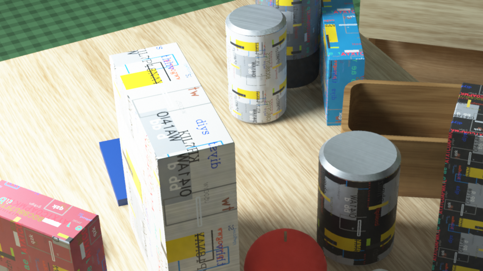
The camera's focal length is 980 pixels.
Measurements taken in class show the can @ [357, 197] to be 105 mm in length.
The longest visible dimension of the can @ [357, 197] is 105 mm.
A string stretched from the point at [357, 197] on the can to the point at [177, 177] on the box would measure 159 mm.
